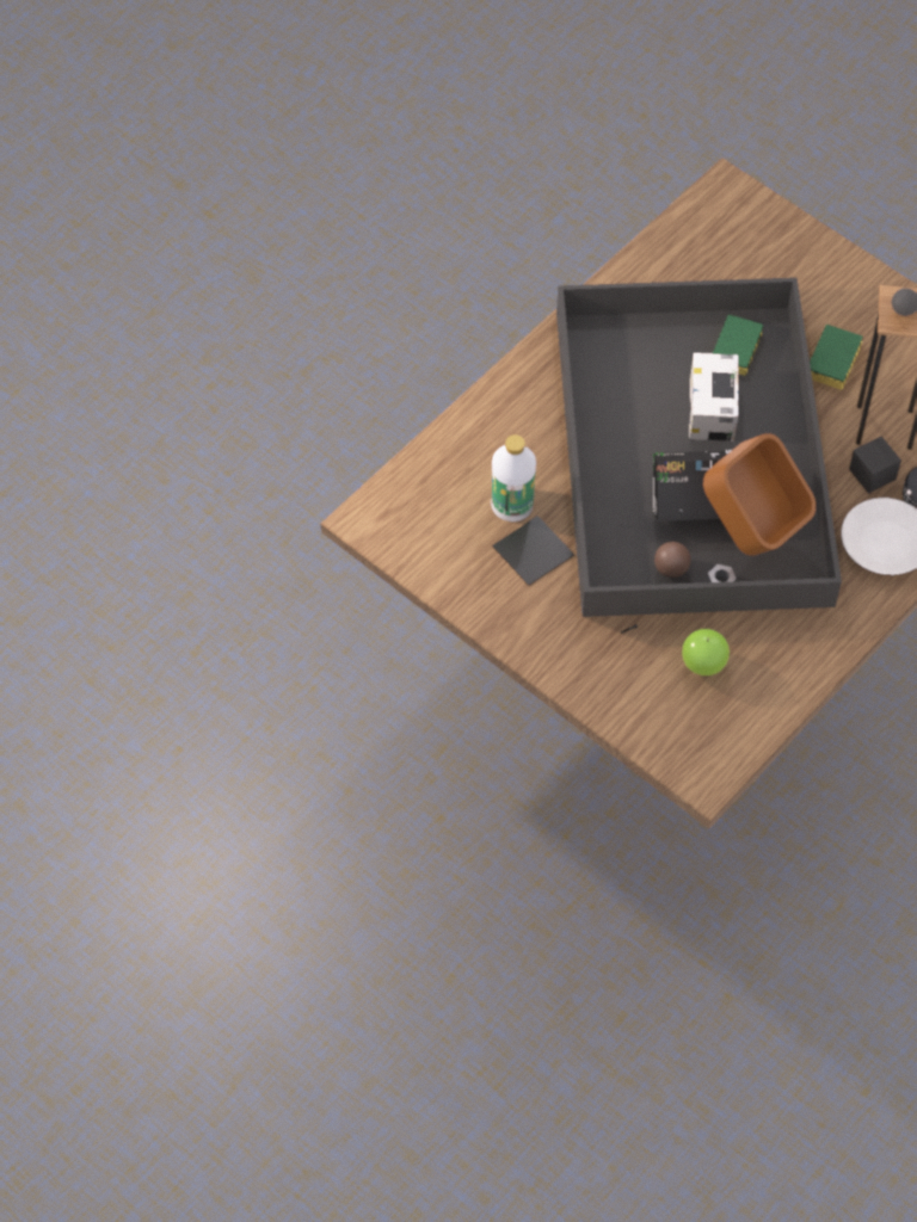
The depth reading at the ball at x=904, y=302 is 13.1 feet.
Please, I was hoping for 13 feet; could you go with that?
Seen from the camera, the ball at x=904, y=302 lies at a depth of 13.1 feet.
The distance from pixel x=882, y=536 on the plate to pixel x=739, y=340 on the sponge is 1.4 feet.
